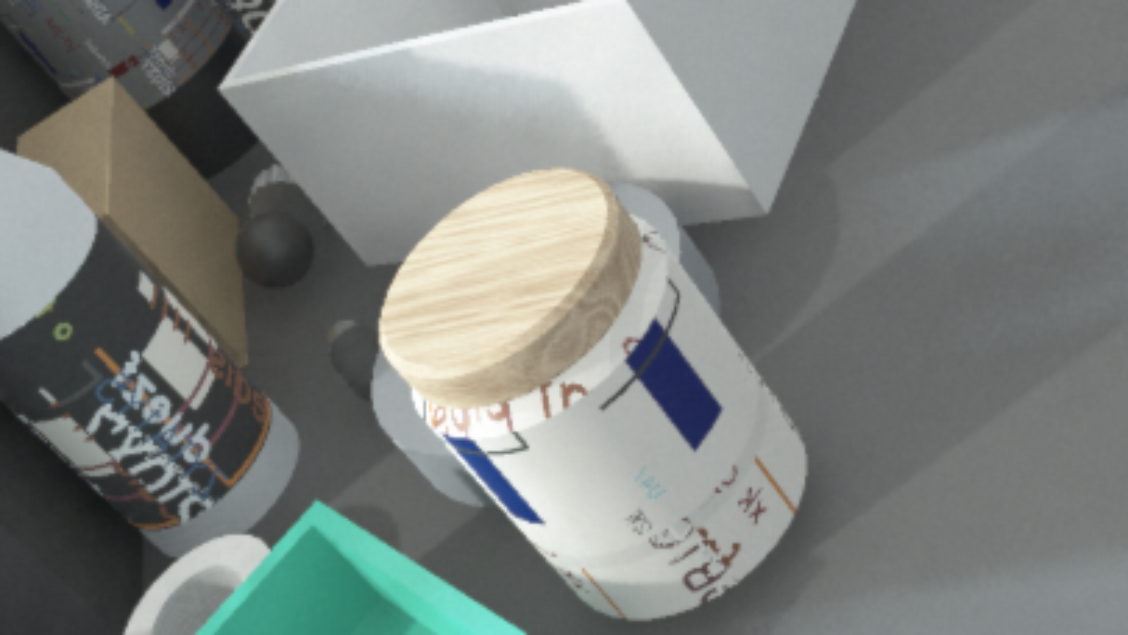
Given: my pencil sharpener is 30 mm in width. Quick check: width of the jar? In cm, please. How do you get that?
Depth ≈ 46.0 cm
Edges: (487, 489), (705, 302)
Size in the image = √((705 − 487)² + (489 − 302)²) = 287 px
Focal length ≈ 1970 px
True size = depth × size in the image / focal length = 46.0 × 287 / 1970 = 6.7 cm
